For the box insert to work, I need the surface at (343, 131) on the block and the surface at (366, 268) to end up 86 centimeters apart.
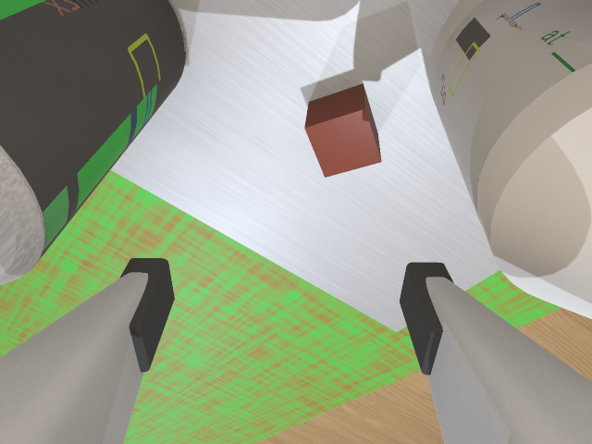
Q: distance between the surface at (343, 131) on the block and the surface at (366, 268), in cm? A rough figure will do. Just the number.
11
